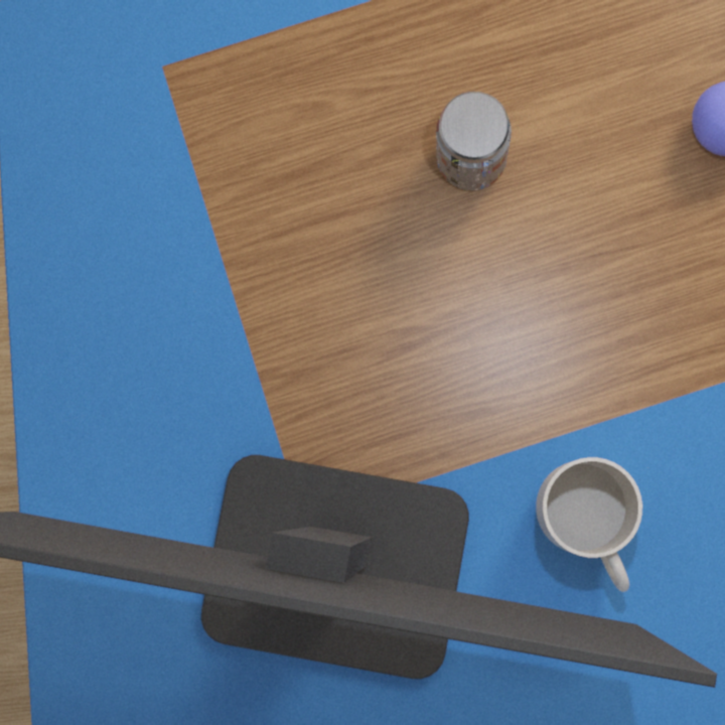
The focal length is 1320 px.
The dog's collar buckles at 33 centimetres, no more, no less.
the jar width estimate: 6 centimetres
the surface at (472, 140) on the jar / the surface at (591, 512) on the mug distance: 35 centimetres
